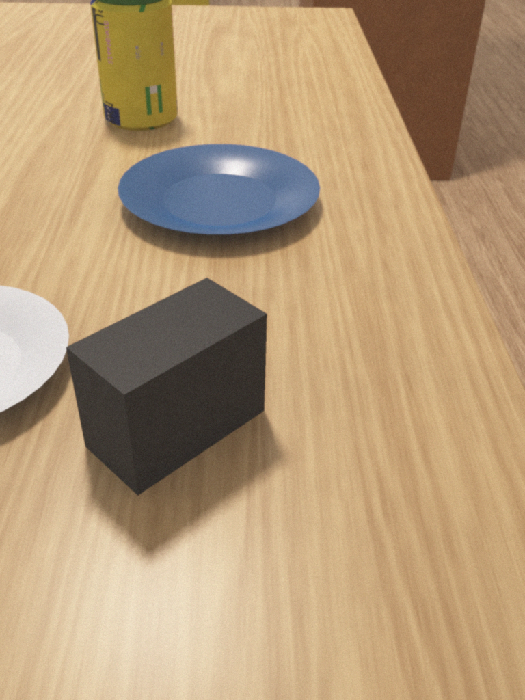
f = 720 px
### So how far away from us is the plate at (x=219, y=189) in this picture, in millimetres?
688 mm.

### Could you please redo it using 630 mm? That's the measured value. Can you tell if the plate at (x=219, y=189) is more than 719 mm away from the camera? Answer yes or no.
No.

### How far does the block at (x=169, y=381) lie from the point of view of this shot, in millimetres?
342 mm.

